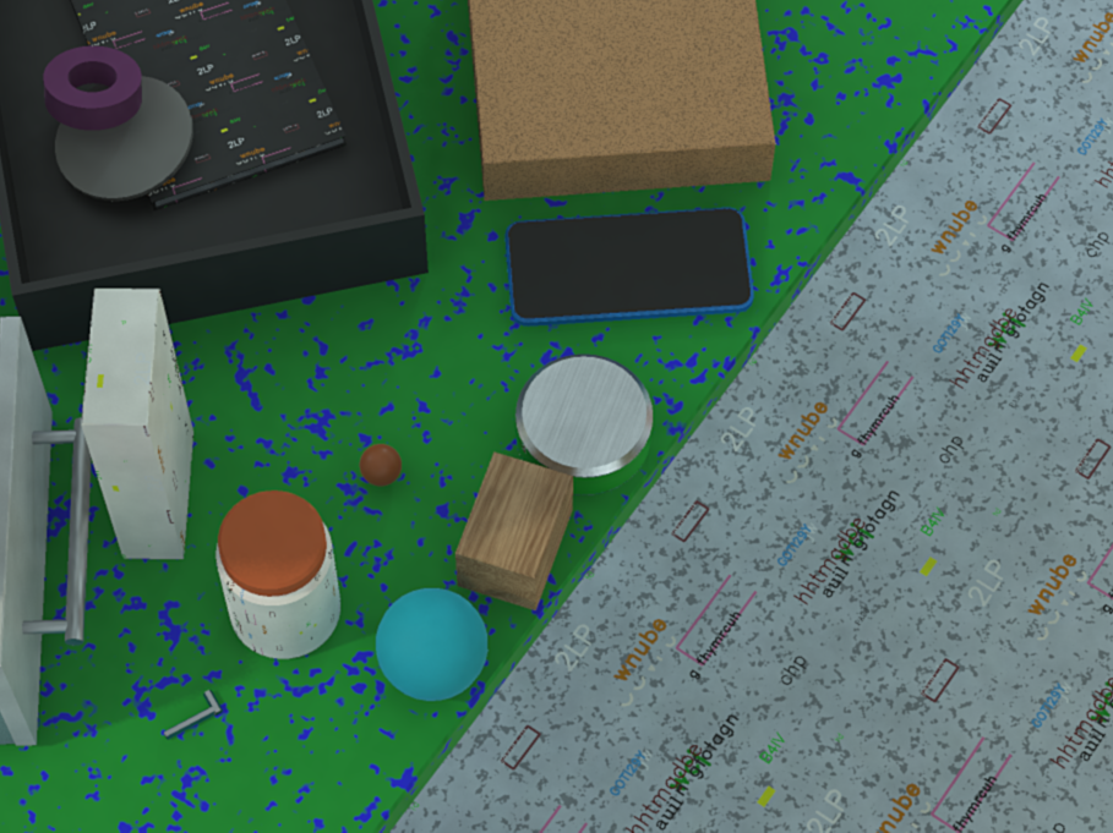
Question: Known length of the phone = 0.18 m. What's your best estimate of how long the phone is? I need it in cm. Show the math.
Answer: Physical span = 18.0 cm, as given
No estimate is needed, so the answer is 18.0 cm.
